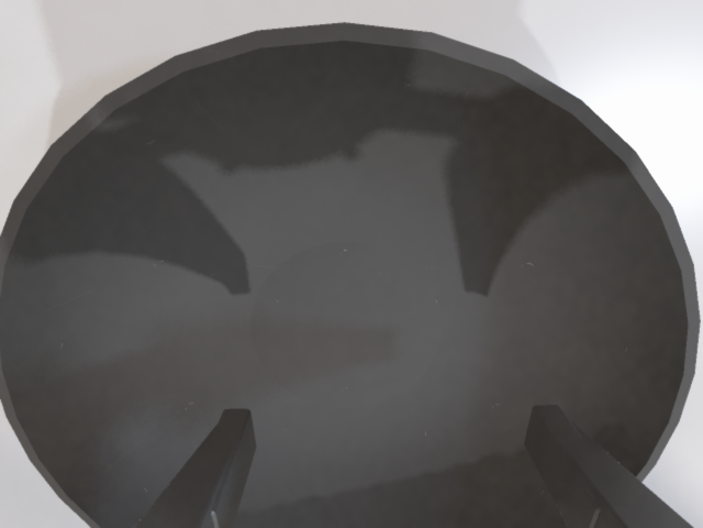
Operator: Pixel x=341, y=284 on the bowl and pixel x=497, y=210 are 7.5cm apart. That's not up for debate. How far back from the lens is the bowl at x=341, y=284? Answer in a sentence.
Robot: Along the camera's viewing axis, the bowl at x=341, y=284 is 16.6cm out.
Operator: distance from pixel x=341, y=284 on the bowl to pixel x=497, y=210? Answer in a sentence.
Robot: A straight line from pixel x=341, y=284 on the bowl to pixel x=497, y=210 would be 7.5cm long.
